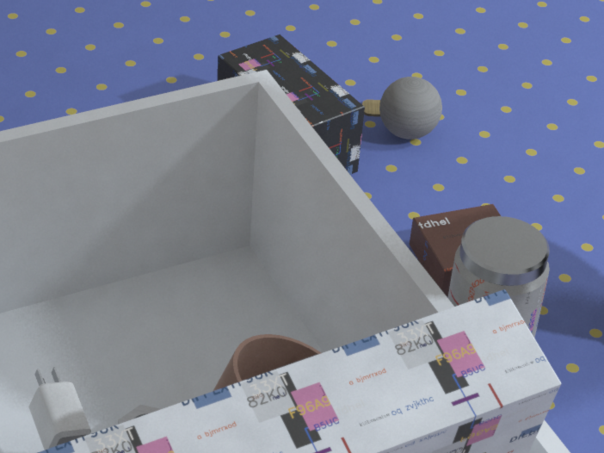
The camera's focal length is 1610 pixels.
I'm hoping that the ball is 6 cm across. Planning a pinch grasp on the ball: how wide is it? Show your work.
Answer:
Depth: about 145.4 cm
Endpoints: (388, 129), (432, 85)
Apparent span = sqrt((432 - 388)^2 + (129 - 85)^2) = 62 px
Actual span = depth * apparent span / focal length = 145.4 * 62 / 1610 = 5.6 cm
